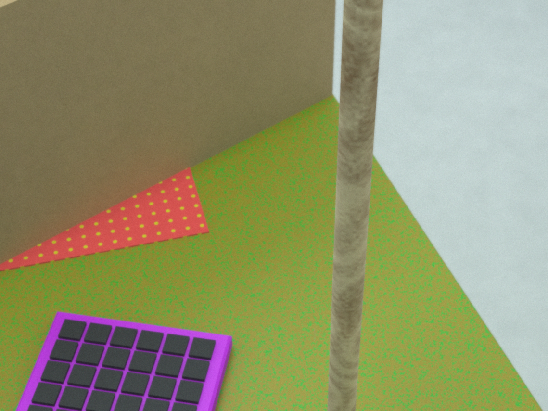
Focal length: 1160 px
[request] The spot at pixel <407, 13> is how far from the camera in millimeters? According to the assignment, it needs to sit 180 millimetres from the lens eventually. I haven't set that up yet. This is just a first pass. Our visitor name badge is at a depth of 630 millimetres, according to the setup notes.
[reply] 2474 millimetres
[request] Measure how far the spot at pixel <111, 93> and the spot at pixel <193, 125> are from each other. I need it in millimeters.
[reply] 97 millimetres
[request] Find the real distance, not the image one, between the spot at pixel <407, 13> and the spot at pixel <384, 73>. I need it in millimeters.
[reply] 214 millimetres
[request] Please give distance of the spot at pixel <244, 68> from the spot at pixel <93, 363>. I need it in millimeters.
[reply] 281 millimetres
